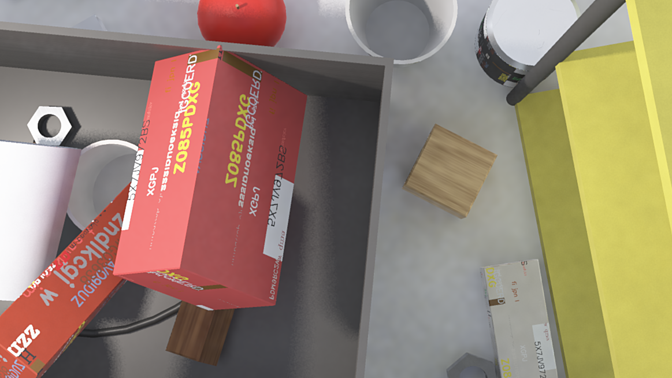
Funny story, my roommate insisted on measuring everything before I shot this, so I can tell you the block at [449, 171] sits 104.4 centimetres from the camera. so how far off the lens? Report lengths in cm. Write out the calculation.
Depth = 104.4 cm (from the question)
No estimate is needed, so the answer is 104.4 cm.
